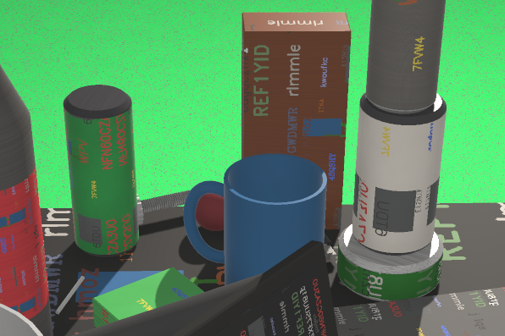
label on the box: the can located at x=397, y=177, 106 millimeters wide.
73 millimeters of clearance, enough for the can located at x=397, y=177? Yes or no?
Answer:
no
